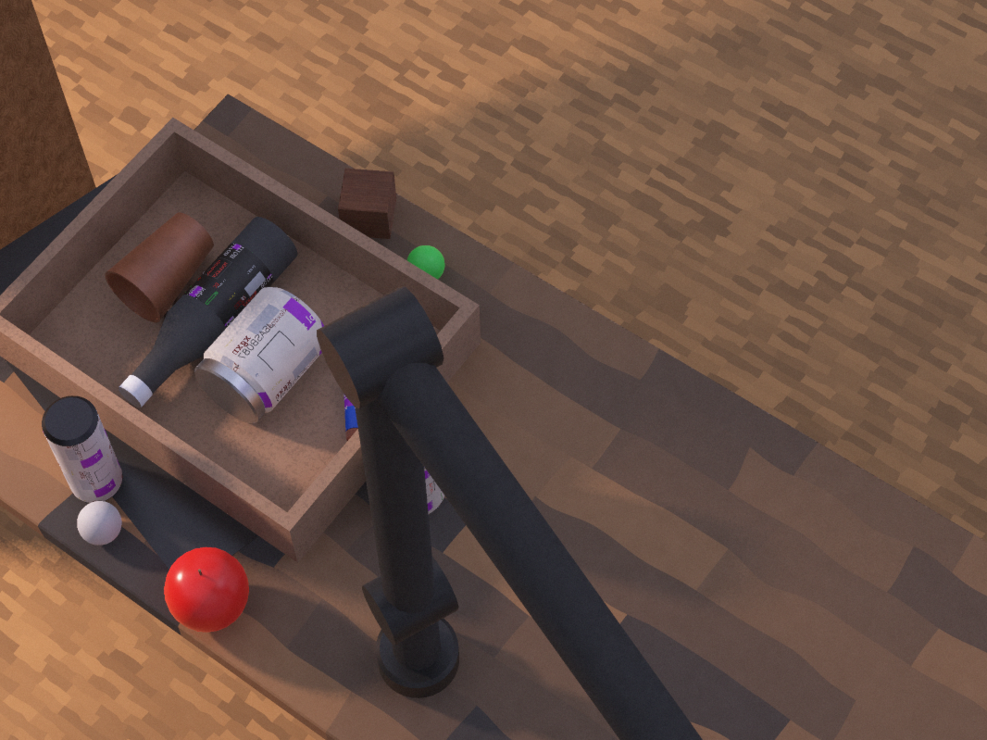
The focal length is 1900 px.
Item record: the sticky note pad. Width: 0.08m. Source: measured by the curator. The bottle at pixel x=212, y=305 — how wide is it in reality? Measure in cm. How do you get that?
Depth ≈ 191.9 cm
Endpoints: (183, 295), (222, 332)
Span in the image = √((222 - 183)² + (332 - 295)²) = 54 px
True span = depth · span in the image / focal length = 191.9 · 54 / 1900 = 5.5 cm
